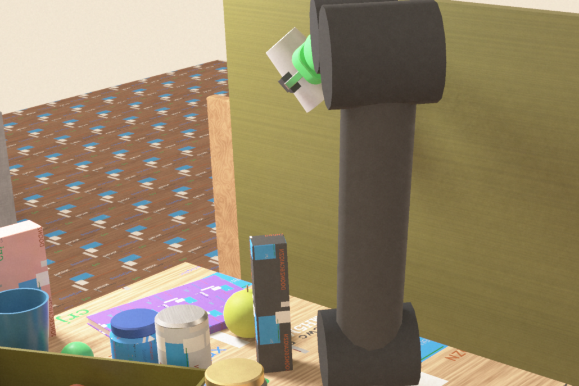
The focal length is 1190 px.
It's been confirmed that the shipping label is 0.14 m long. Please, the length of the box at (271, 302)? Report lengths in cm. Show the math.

Depth: about 155.6 cm
Edges: (267, 235), (275, 371)
Size in pixels = sqrt((275 - 267)^2 + (371 - 235)^2) = 136 px
Actual size = depth * size in pixels / focal length = 155.6 * 136 / 1190 = 17.8 cm
